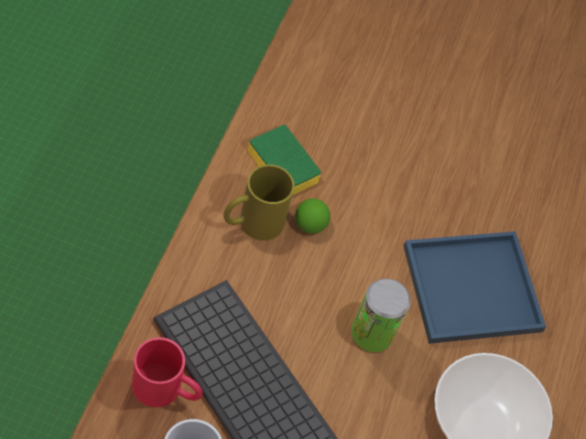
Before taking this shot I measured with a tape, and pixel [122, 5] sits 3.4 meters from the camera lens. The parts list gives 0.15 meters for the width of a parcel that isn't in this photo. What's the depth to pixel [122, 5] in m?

3.4 meters

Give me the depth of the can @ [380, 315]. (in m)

1.77 meters

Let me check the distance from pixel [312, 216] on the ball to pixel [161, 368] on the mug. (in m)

0.35 meters

